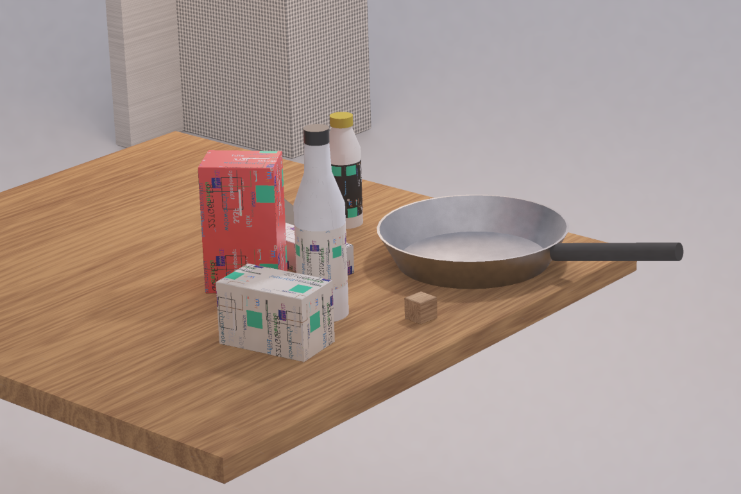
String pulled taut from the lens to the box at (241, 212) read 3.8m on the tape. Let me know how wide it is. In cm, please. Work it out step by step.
Distance from the camera = 380.0 cm (given)
Opposite edges: (200, 222), (284, 218)
Apparent size = √((284 − 200)² + (222 − 218)²) = 84 px
Focal length ≈ 2270 px
Actual size = distance from the camera × apparent size / focal length = 380.0 × 84 / 2270 = 14.1 cm
